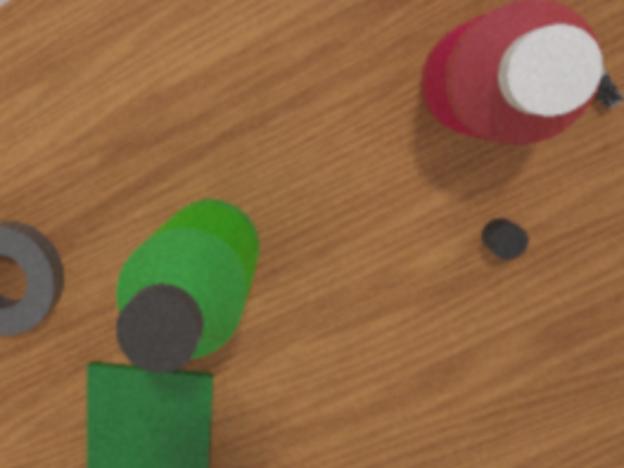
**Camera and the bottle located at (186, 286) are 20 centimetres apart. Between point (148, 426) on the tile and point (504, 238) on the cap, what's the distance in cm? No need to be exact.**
about 17 centimetres

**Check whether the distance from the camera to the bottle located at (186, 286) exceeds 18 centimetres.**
yes

